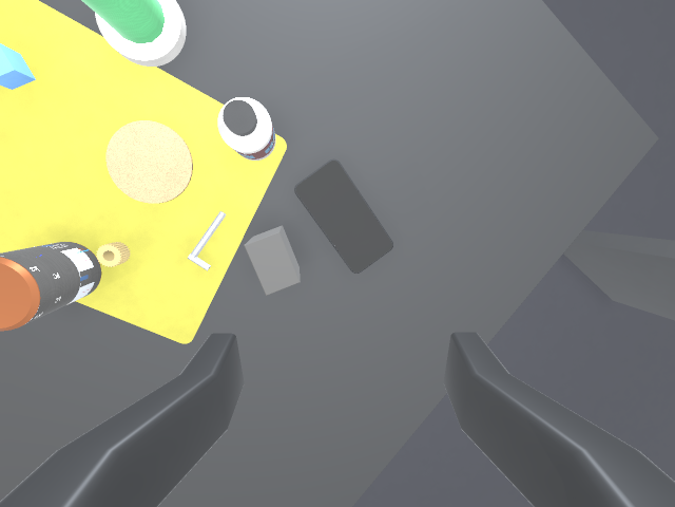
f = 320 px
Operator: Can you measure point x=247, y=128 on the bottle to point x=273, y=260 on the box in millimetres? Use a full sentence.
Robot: A straight line from point x=247, y=128 on the bottle to point x=273, y=260 on the box would be 137 mm long.
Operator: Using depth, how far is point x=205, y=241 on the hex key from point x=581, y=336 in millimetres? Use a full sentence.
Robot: Going straight from point x=205, y=241 on the hex key to point x=581, y=336 covers 1765 mm.
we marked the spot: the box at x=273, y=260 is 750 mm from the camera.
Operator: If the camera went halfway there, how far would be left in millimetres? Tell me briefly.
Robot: It works out to 375 mm.
